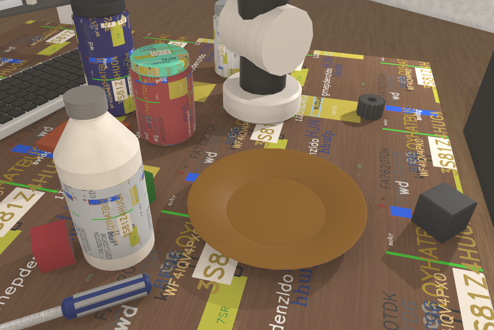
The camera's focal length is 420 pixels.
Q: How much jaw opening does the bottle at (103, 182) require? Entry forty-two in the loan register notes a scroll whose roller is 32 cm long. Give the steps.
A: Distance from the camera ≈ 34.2 cm
Opposite edges: (63, 189), (142, 164)
Size in the image = √((142 − 63)² + (189 − 164)²) = 83 px
Actual size = distance from the camera × size in the image ÷ focal length = 34.2 × 83 ÷ 420 = 6.8 cm
